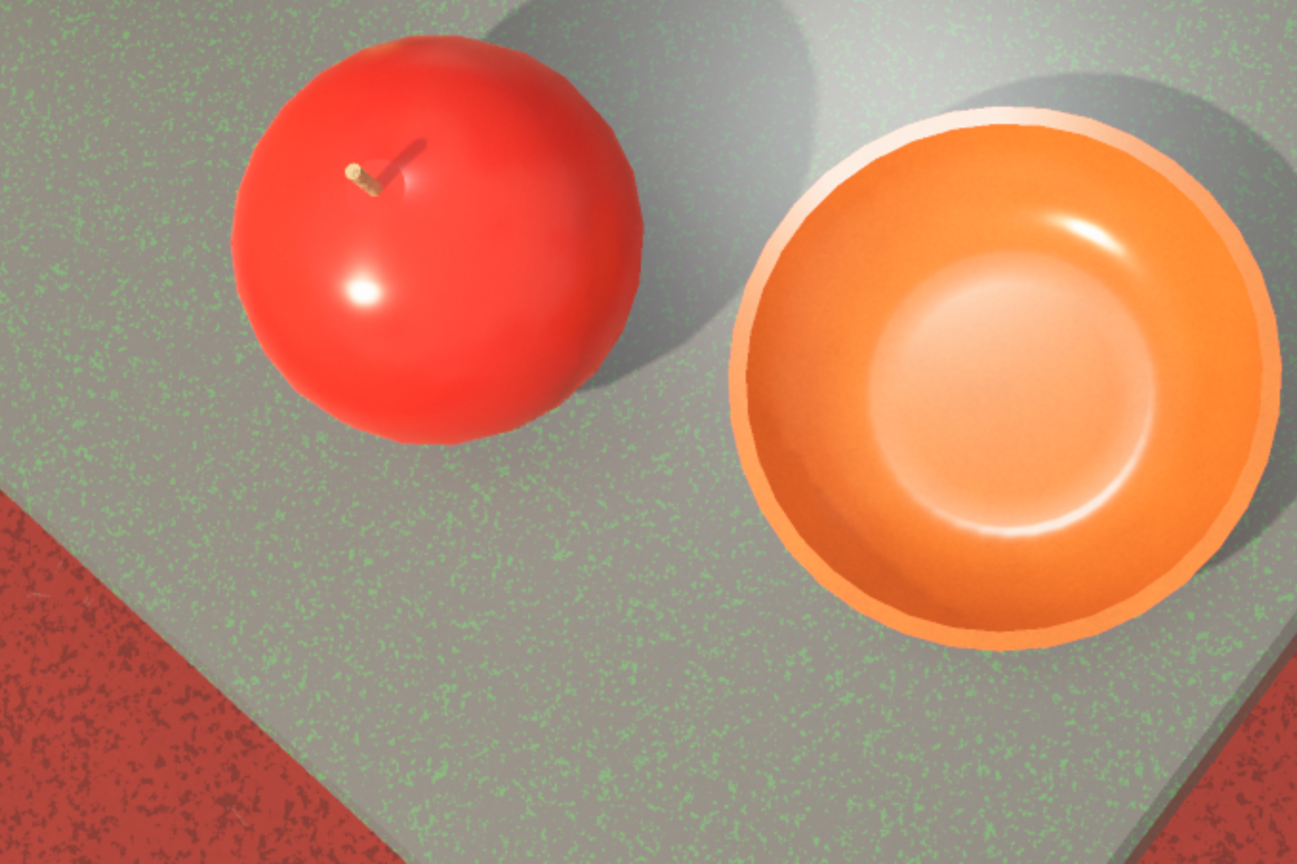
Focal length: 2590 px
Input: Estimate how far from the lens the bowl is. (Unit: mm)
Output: 441 millimetres
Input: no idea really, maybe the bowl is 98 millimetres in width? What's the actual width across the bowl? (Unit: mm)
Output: 91 millimetres
